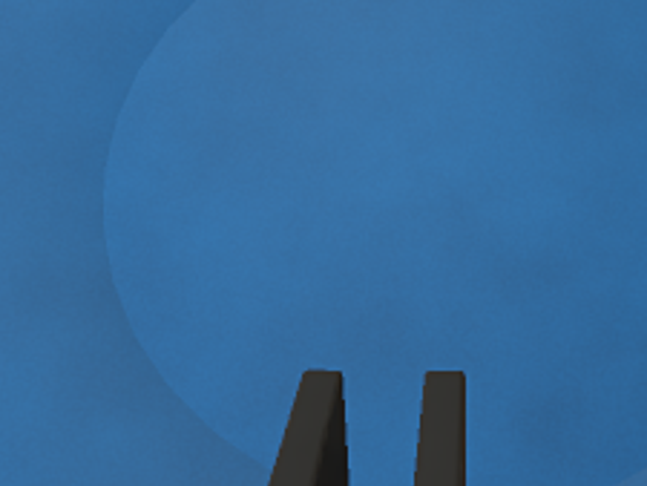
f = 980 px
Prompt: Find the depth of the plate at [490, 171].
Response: approximately 0.201 m

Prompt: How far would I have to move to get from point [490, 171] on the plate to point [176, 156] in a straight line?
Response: approximately 0.065 m

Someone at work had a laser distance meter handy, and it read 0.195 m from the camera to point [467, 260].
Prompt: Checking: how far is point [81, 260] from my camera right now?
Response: approximately 0.202 m

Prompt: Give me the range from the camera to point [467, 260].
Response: 0.195 m

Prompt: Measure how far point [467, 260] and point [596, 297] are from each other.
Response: approximately 0.027 m

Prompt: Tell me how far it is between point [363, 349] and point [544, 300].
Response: approximately 0.037 m

